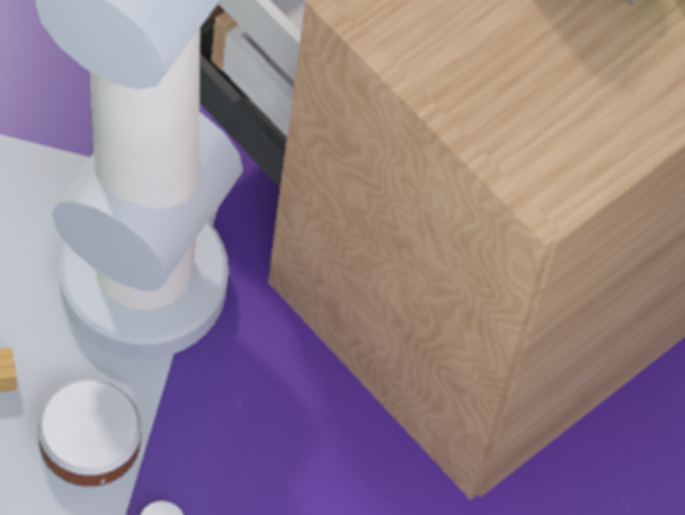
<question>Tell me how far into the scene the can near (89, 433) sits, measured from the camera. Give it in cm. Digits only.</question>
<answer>252</answer>
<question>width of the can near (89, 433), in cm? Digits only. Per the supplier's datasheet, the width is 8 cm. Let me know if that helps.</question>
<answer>8</answer>
